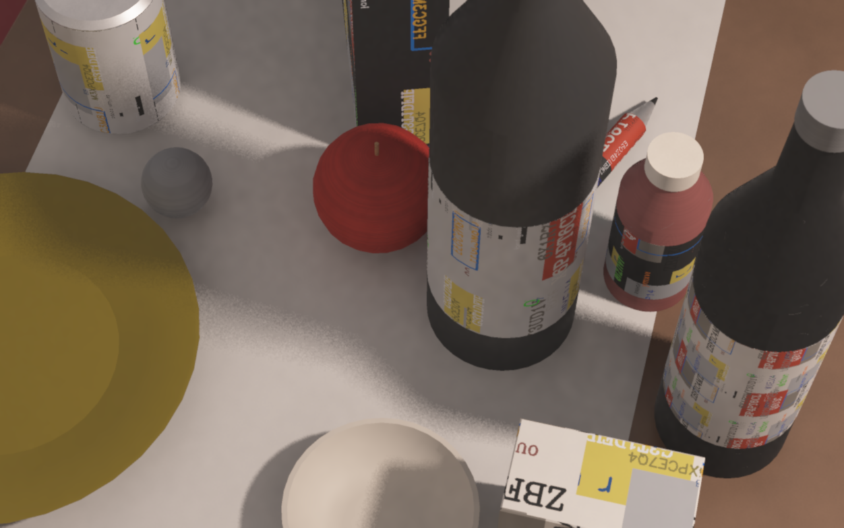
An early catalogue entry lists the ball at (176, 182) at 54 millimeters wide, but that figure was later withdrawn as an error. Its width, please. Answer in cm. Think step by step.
Depth ≈ 97.6 cm
Edge pixels: (142, 175), (211, 189)
Size in pixels = sqrt((211 - 142)^2 + (189 - 175)^2) = 70 px
Focal length ≈ 1640 px
Real size = depth * size in pixels / focal length = 97.6 * 70 / 1640 = 4.2 cm
